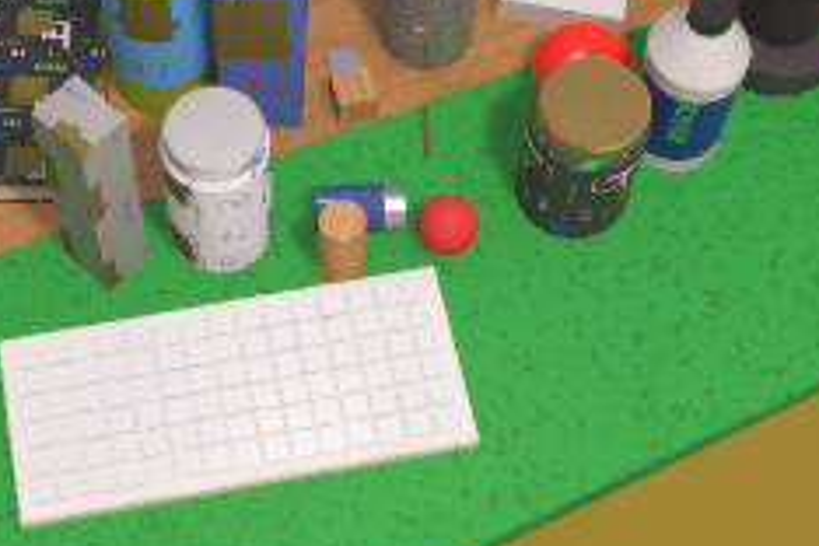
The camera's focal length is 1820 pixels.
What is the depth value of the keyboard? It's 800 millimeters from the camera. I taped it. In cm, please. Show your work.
Distance from the camera ≈ 80.0 cm (from the question)
So the depth is 80.0 cm.
